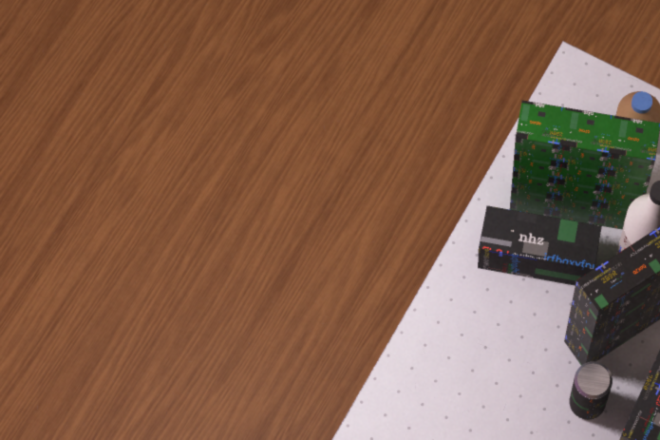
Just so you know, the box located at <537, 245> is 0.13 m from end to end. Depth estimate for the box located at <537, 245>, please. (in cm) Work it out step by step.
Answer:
Physical size = 13.0 cm (as stated)
Opposite edges: (480, 236), (595, 257)
Size in pixels = √((595 − 480)² + (257 − 236)²) = 117 px
Focal length ≈ 1880 px
Depth = focal length × physical size ÷ size in pixels = 1880 × 13.0 ÷ 117 = 208.9 cm
